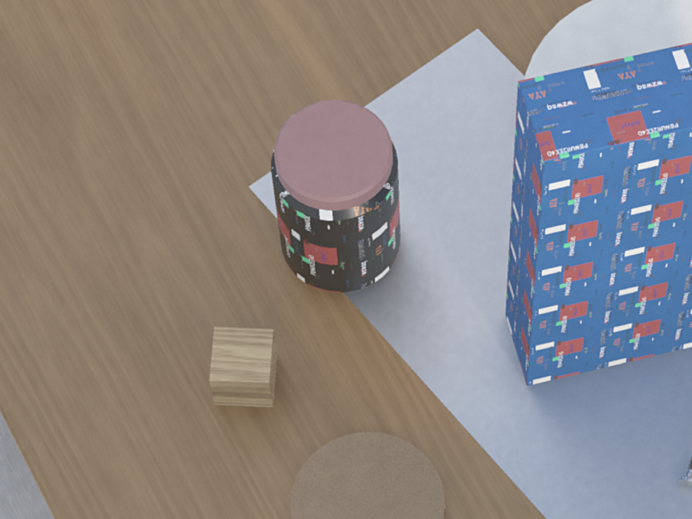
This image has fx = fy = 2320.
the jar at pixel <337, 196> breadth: 0.08 meters
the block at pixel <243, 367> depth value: 1.5 meters
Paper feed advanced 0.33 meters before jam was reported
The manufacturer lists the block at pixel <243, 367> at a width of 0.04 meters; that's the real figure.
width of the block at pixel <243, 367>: 0.04 meters
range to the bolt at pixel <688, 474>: 1.43 meters
